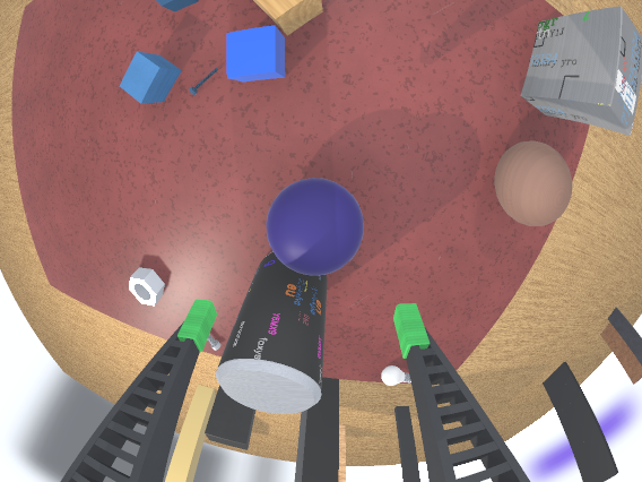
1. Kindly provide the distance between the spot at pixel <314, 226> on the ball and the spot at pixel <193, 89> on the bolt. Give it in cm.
approx. 14.3 cm
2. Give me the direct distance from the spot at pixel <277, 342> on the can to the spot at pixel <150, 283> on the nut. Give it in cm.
approx. 19.5 cm
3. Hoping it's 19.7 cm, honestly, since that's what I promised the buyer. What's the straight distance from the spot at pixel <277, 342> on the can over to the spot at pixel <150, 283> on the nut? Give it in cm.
approx. 19.5 cm
